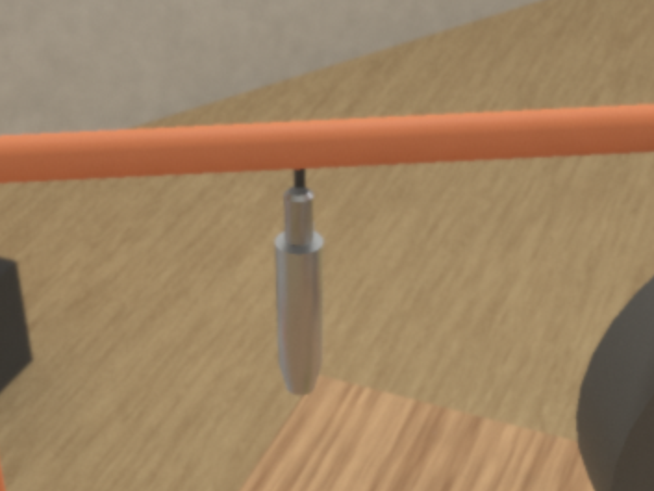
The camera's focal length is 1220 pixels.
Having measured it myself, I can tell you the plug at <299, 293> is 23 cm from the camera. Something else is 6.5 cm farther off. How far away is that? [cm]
That would be 29.5 cm.
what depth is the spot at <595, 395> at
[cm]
24.7 cm from the camera.
